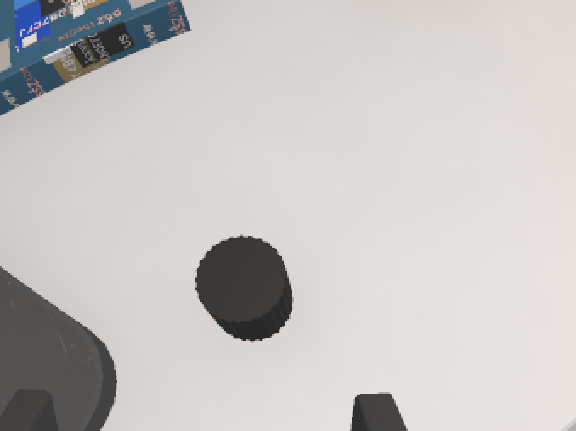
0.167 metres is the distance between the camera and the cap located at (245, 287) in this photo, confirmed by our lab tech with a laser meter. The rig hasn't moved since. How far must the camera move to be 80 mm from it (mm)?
87
